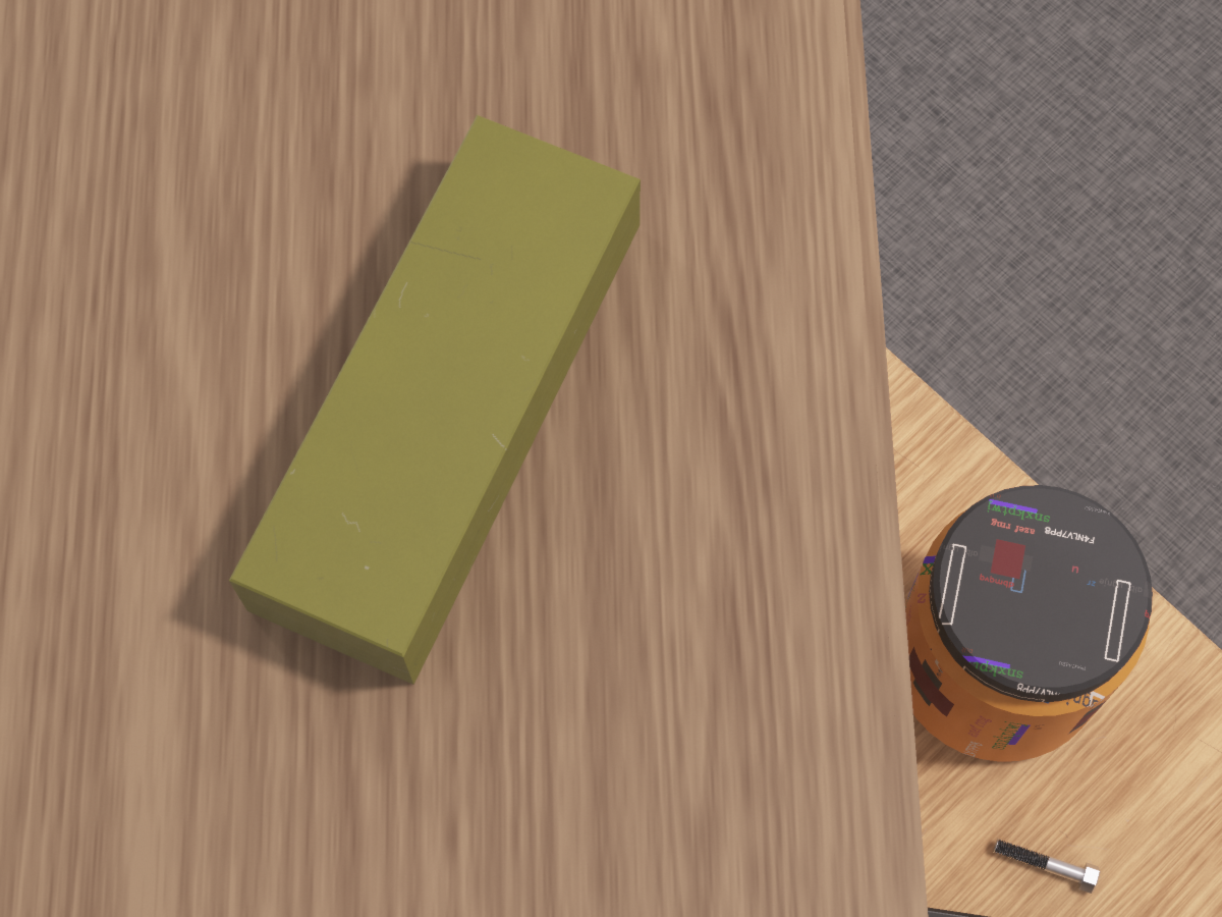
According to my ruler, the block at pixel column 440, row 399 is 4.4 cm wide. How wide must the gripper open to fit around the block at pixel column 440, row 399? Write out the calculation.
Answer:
Physical span ~ 4.4 cm (given)
No estimate is needed, so the answer is 4.4 cm.
